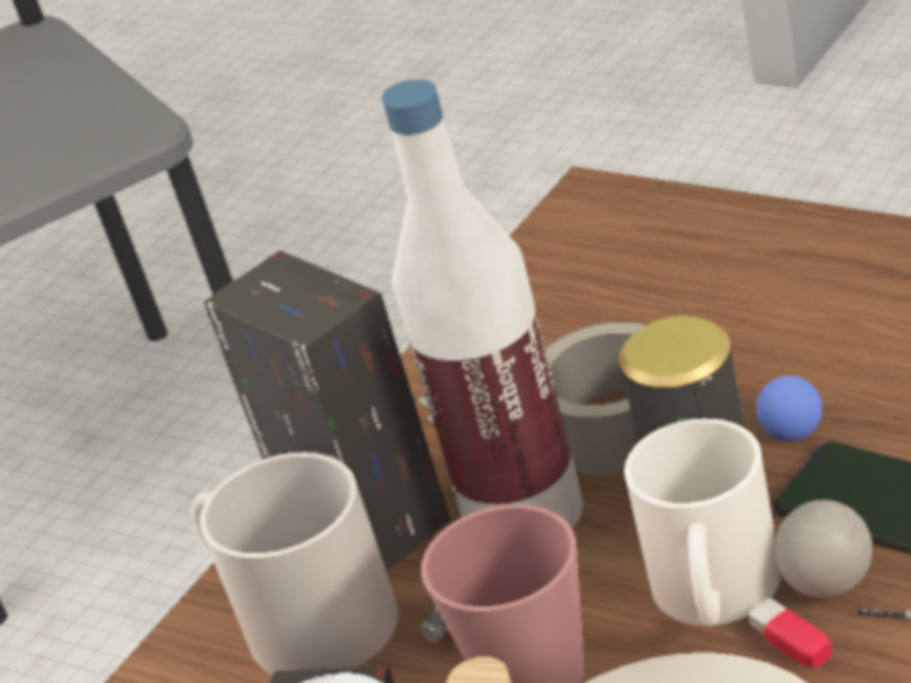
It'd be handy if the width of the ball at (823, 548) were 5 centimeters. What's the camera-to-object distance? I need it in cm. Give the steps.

True size: about 5.4 cm
Edge pixels: (776, 549), (870, 549)
Size in pixels = 870 - 776 = 94 px
Focal length: about 2140 px
Distance = focal length * true size / size in pixels = 2140 * 5.4 / 94 = 122.9 cm
